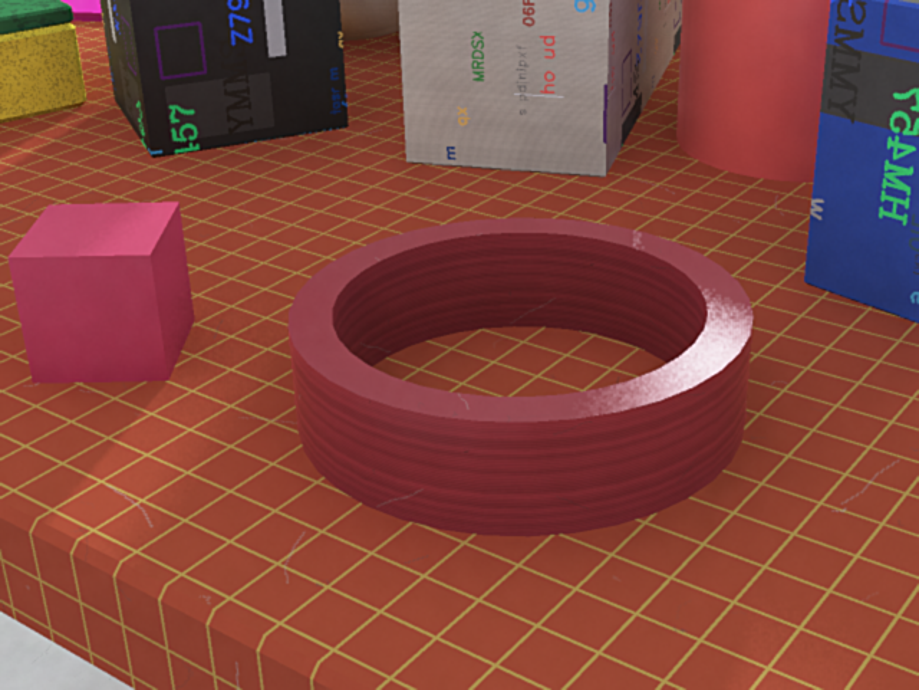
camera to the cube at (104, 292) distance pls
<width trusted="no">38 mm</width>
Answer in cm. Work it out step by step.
Actual span ≈ 4.1 cm
Edges: (15, 294), (189, 290)
Span in pixels = √((189 − 15)² + (294 − 290)²) = 174 px
Focal length ≈ 1360 px
Distance = focal length × actual span ÷ span in pixels = 1360 × 4.1 ÷ 174 = 32.0 cm
